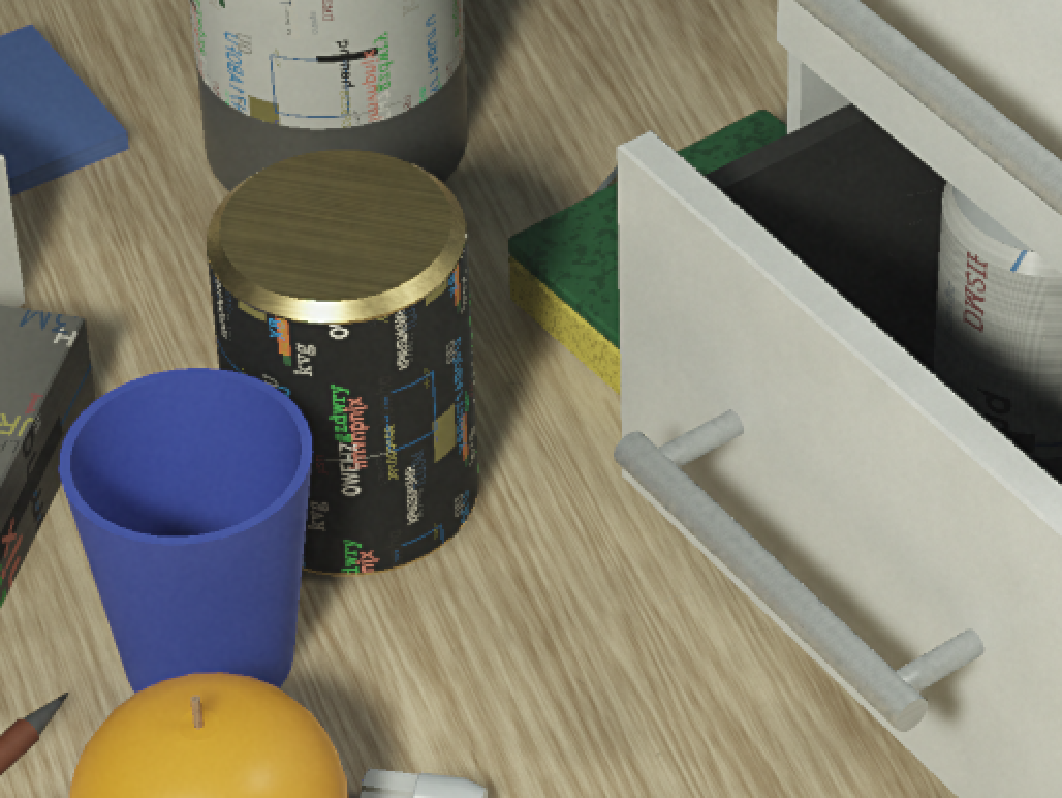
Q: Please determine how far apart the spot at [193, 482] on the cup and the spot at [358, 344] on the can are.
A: About 7.2 cm
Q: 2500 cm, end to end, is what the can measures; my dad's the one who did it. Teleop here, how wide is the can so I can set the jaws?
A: About 7 cm
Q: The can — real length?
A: About 12.6 cm, going by the photo. Is 2500 cm a typo?
